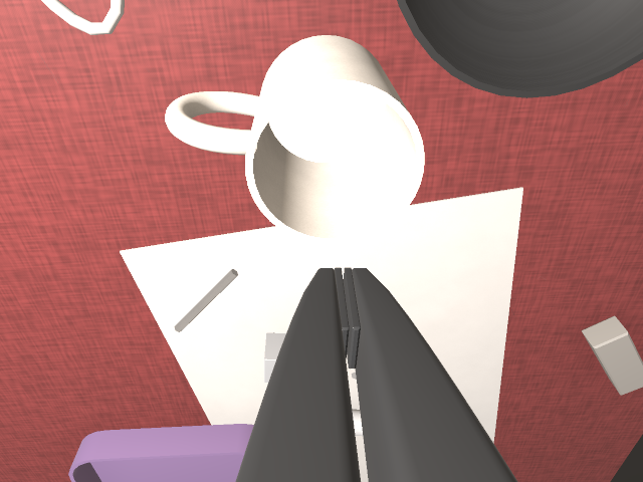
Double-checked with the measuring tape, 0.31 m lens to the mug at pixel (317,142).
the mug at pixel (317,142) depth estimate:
0.31 m
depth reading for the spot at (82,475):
0.51 m
